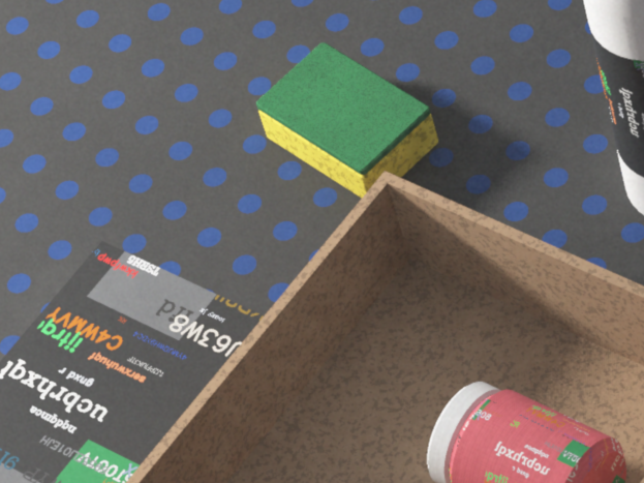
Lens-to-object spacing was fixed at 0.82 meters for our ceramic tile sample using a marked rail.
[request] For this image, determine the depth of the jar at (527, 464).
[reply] roughly 2.12 meters
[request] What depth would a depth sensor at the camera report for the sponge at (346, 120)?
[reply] roughly 2.34 meters
